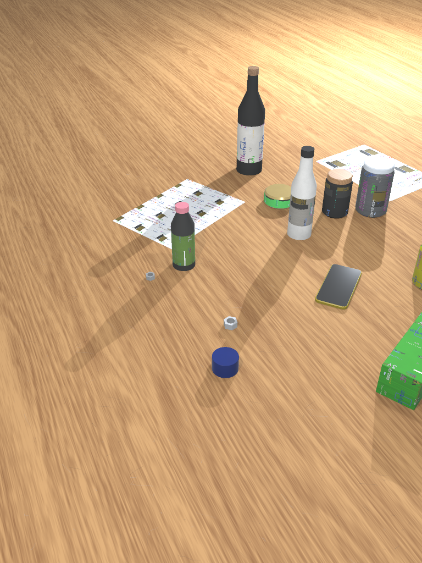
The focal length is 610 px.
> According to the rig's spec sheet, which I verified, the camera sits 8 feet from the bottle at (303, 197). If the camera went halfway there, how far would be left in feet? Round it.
4
